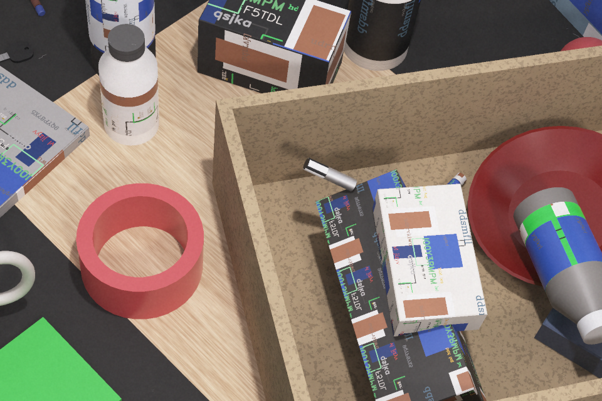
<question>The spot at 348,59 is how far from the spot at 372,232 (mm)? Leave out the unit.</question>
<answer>261</answer>
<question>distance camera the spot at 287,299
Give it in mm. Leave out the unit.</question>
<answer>920</answer>
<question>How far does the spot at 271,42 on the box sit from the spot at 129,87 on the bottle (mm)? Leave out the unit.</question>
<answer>136</answer>
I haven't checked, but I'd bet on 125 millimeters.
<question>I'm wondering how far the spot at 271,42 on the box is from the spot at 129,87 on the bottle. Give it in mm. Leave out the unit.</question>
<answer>136</answer>
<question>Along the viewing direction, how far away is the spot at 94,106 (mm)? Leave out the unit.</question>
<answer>1014</answer>
